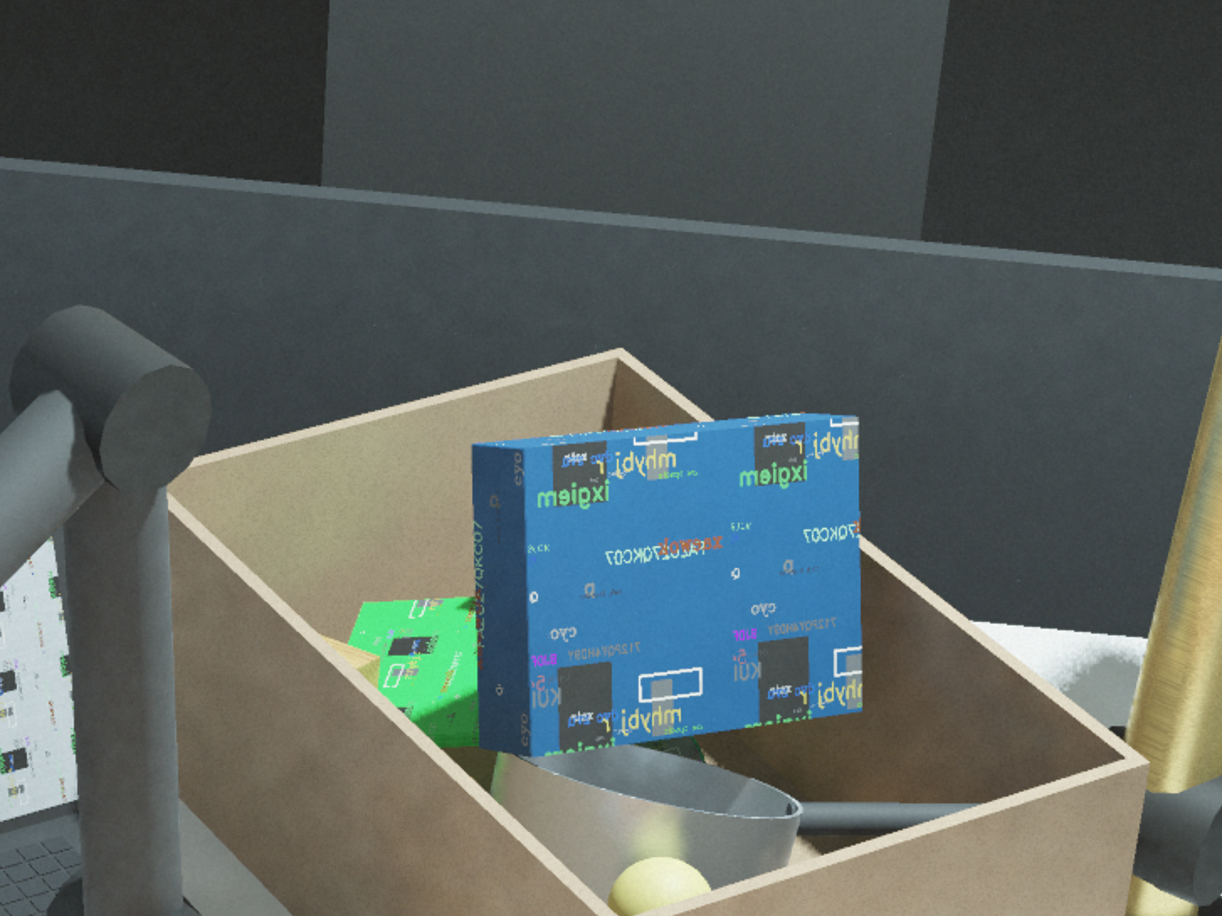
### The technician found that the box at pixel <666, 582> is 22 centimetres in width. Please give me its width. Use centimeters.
22 centimetres

